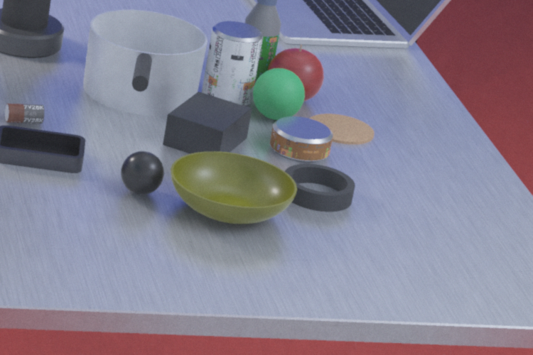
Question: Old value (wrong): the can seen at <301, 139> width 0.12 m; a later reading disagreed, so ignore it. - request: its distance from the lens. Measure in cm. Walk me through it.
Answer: Real size ≈ 8.2 cm
Opposite edges: (272, 133), (330, 145)
Apparent size = √((330 − 272)² + (145 − 133)²) = 59 px
Focal length ≈ 2150 px
Distance from the camera = focal length × real size ÷ apparent size = 2150 × 8.2 ÷ 59 = 298.8 cm
